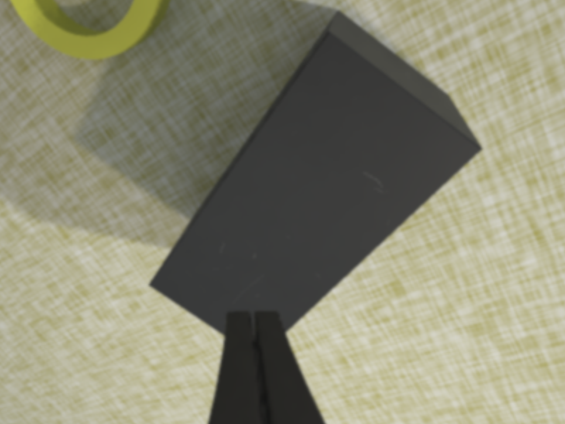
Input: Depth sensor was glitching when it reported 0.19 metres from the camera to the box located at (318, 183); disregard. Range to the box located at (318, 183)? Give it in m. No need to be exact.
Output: Approximately 0.23 metres.
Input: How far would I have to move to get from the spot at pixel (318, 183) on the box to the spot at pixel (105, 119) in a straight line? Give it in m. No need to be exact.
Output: It comes to 0.19 metres.
